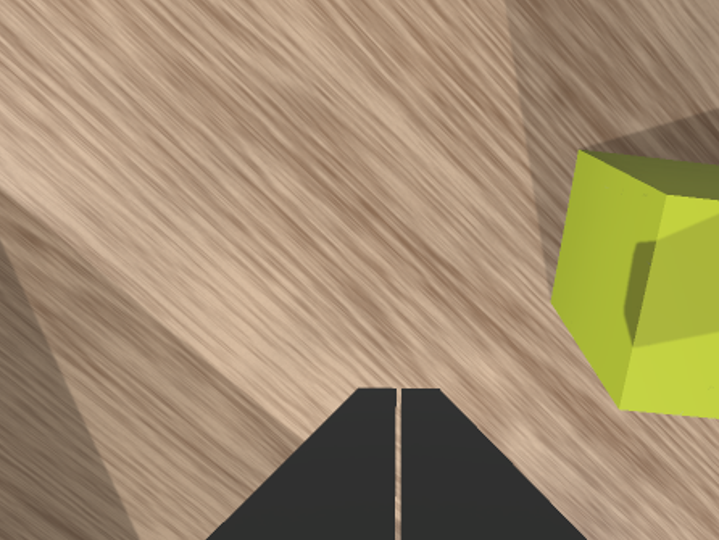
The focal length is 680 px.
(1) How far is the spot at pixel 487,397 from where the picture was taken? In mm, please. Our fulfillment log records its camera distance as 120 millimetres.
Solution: 120 millimetres
